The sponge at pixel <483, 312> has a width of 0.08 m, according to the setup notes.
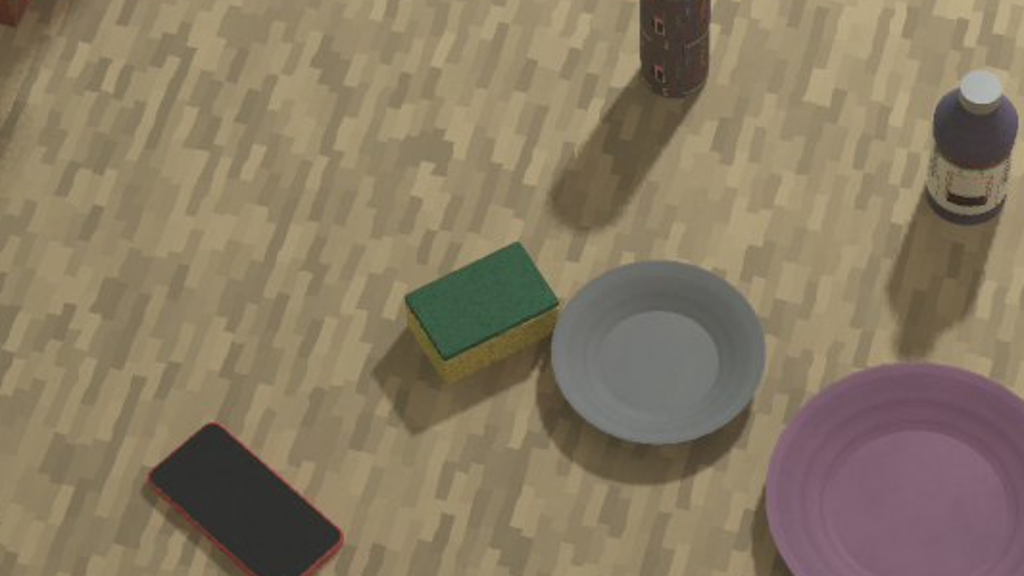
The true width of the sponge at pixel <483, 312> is 0.08 m.
